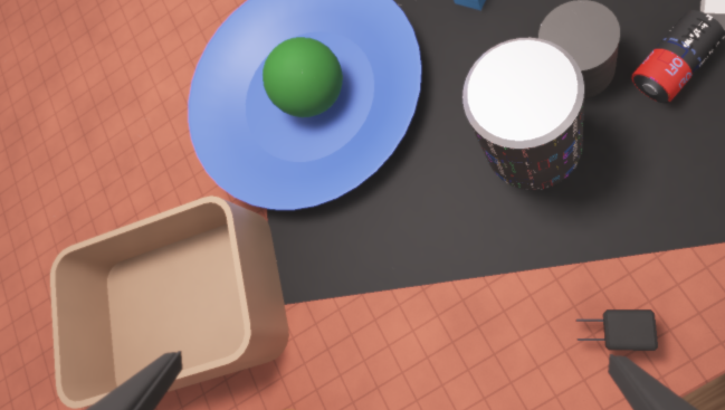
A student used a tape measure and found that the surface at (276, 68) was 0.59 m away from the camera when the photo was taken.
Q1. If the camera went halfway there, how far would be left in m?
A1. 0.295 m

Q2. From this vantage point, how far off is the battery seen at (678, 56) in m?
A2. 0.506 m

